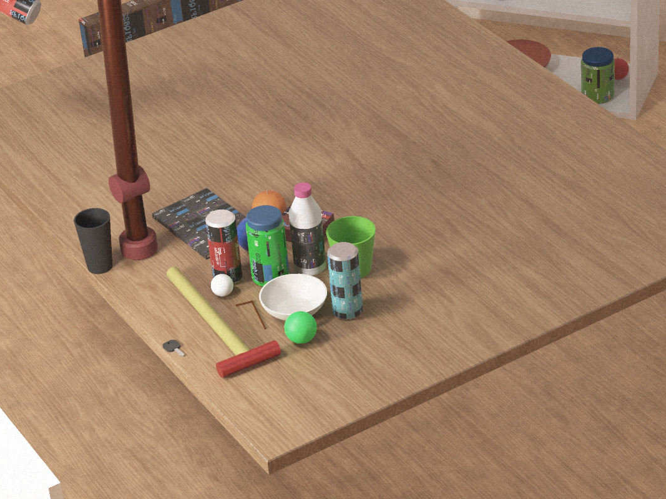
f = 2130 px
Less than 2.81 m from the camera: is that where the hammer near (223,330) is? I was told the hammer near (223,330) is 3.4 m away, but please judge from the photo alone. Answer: nope
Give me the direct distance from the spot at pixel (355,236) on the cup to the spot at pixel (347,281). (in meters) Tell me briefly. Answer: 0.19 m
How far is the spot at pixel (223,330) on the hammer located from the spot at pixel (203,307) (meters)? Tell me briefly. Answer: The distance is about 0.08 m.
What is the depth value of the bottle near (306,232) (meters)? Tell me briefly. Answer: Close to 3.74 m.
